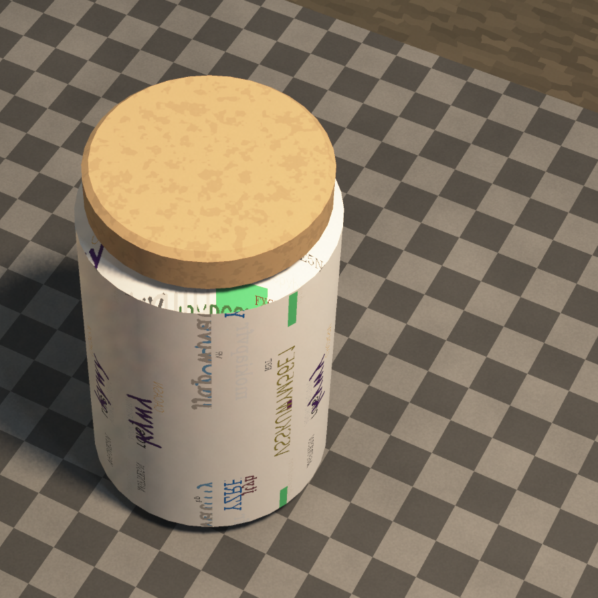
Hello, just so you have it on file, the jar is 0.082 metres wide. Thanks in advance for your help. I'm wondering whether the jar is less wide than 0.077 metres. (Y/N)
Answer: N
